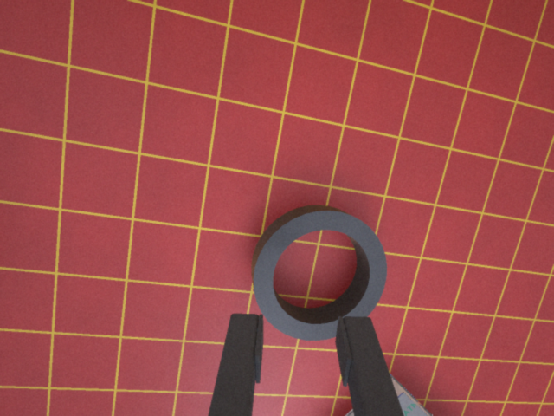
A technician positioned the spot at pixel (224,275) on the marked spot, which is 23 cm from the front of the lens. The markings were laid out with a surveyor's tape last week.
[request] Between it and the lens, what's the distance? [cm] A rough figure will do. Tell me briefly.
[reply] 23 cm, as you mentioned.
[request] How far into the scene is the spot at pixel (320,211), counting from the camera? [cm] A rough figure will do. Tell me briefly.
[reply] Depth: 21 cm.
